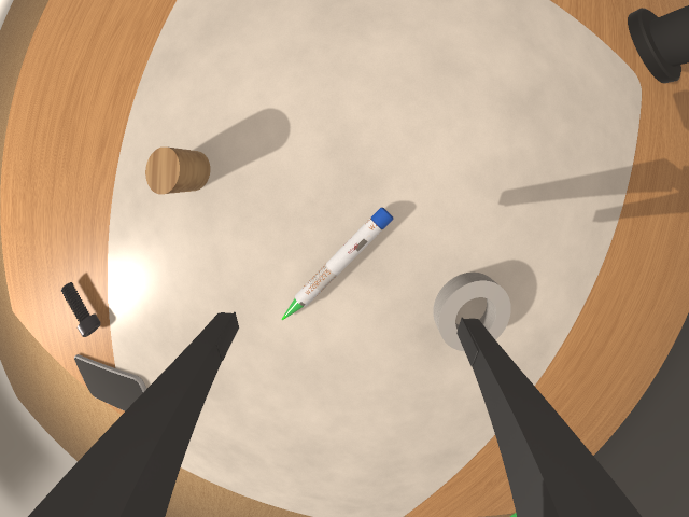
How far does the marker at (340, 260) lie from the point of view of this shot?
184 mm.
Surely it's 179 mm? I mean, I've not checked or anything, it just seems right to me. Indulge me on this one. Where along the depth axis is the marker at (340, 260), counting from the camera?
184 mm.
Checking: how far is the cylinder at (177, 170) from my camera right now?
148 mm.
